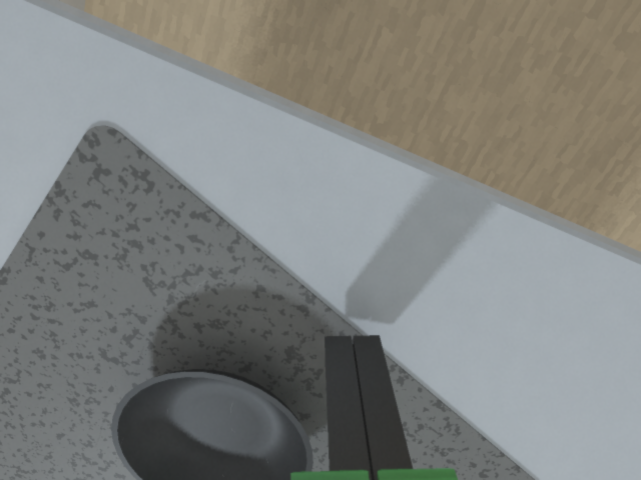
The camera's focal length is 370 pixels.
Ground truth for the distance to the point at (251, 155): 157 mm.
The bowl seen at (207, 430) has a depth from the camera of 215 mm.
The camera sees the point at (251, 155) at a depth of 157 mm.
